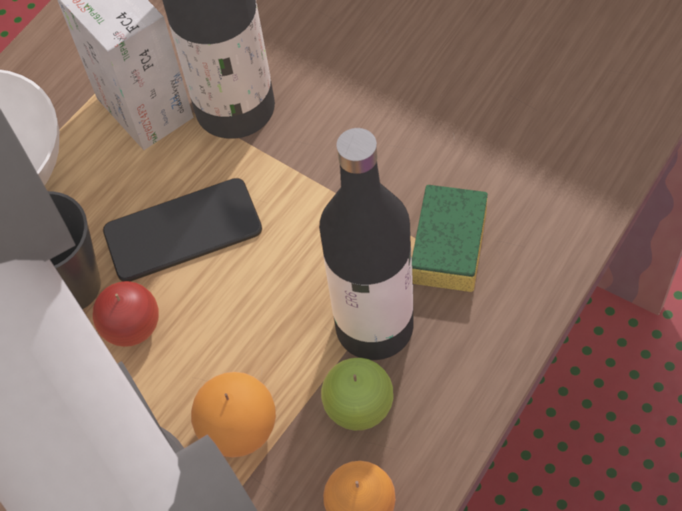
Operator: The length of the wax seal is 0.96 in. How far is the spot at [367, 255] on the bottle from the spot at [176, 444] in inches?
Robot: The distance from the spot at [367, 255] on the bottle to the spot at [176, 444] is 10.2 in.
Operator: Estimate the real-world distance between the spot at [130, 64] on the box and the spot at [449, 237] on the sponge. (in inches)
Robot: Going straight from the spot at [130, 64] on the box to the spot at [449, 237] on the sponge covers 14 in.
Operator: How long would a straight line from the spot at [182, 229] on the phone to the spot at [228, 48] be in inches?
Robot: From the spot at [182, 229] on the phone to the spot at [228, 48] it is 7.5 in.
